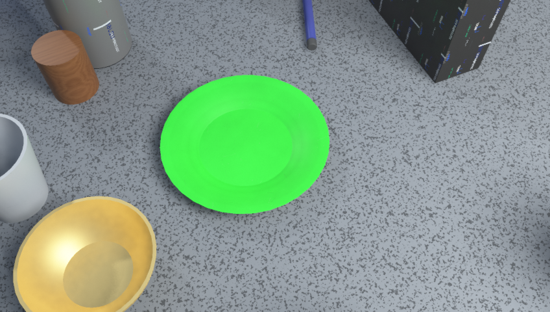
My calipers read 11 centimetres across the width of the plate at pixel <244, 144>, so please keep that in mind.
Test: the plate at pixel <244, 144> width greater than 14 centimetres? no
